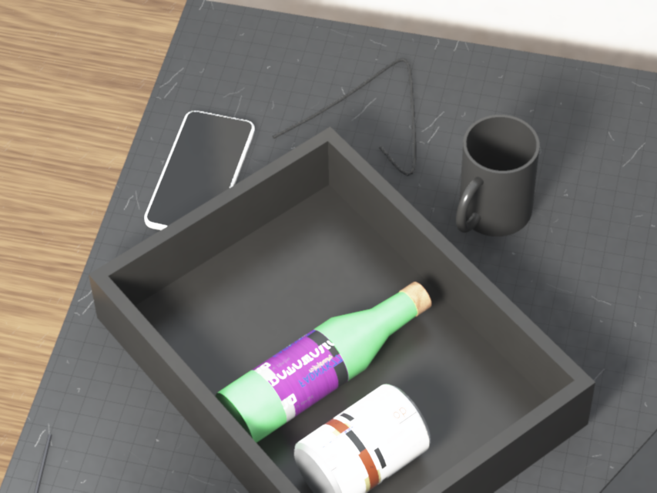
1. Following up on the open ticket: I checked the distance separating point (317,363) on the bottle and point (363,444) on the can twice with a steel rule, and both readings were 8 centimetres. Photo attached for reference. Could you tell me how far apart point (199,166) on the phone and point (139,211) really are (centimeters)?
6 centimetres
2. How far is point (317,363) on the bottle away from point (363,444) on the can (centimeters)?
8 centimetres
